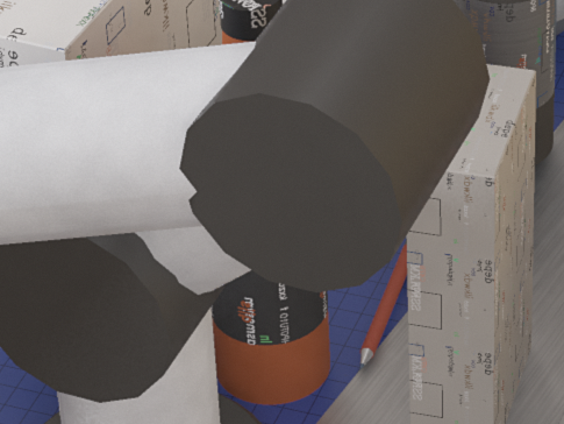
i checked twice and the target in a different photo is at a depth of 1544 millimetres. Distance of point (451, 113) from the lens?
1034 millimetres

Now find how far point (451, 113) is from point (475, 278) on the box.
177 millimetres

